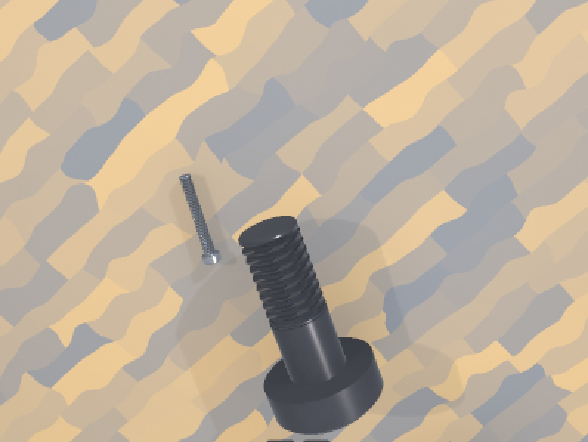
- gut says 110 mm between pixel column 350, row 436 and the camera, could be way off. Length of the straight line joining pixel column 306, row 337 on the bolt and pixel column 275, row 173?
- Estimated: 54 mm.
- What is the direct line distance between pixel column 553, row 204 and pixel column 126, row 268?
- Roughly 146 mm.
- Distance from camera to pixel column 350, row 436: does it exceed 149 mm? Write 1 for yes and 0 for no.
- 1
